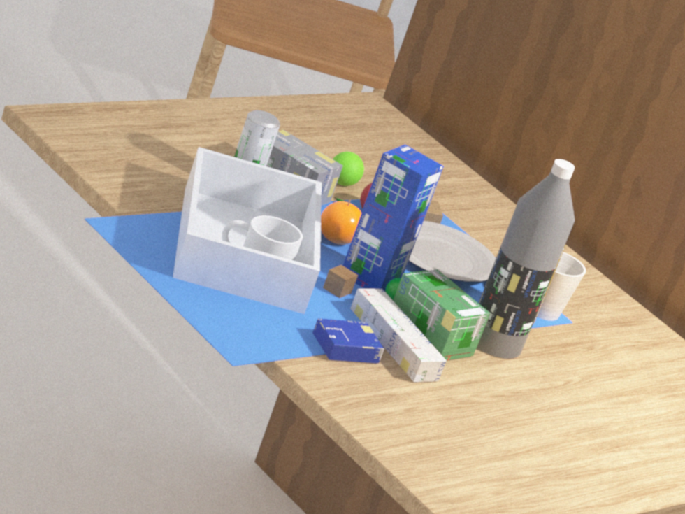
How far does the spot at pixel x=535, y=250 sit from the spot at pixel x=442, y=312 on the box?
0.16 metres.
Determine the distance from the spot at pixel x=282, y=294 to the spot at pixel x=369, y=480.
1.07 metres.
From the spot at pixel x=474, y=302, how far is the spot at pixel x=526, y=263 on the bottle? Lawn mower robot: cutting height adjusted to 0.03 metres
0.1 metres.
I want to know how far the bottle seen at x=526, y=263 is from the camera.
3.49 metres.
